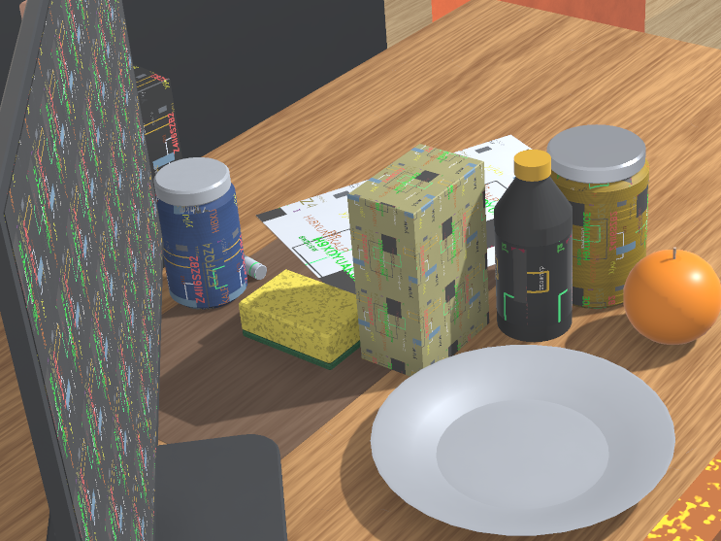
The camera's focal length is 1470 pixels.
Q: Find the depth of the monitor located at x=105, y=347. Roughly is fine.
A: 81 cm
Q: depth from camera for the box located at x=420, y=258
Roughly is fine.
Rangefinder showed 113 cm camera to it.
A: 113 cm
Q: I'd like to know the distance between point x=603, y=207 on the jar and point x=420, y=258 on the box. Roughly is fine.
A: 17 cm
